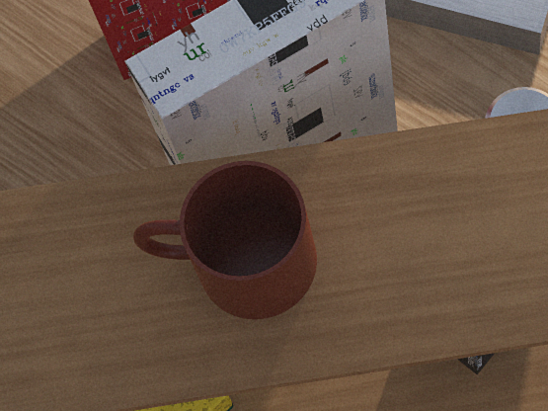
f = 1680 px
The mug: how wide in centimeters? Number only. 10.7
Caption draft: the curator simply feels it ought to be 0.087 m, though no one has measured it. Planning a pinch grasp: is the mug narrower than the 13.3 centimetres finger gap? yes
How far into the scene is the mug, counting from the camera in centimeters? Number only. 118
